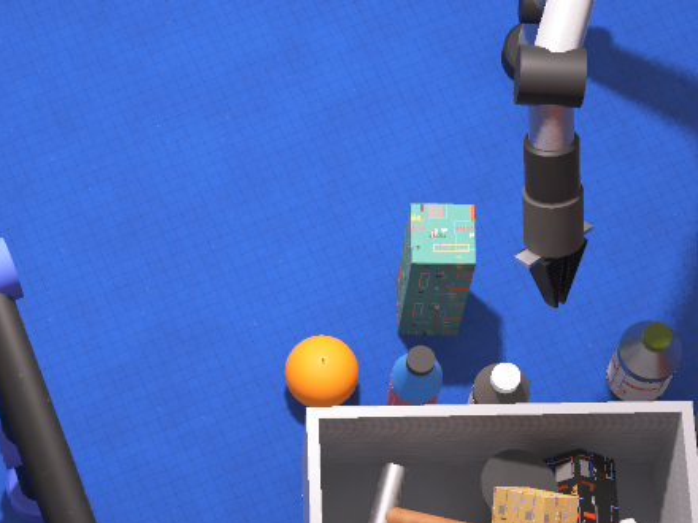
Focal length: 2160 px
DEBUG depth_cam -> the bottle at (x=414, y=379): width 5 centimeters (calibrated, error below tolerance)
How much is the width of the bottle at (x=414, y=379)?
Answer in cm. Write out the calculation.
Actual size ≈ 5.0 cm (from the question)
Answer: 5.0 cm
